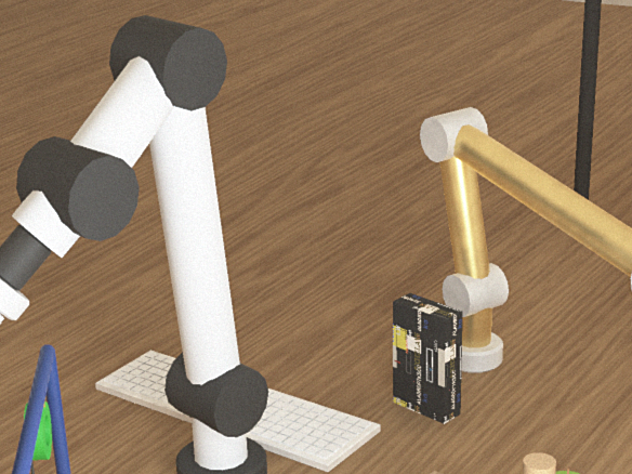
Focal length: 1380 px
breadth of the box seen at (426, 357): 10 cm
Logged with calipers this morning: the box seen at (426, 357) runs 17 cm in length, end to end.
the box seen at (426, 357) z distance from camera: 191 cm
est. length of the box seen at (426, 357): 17 cm
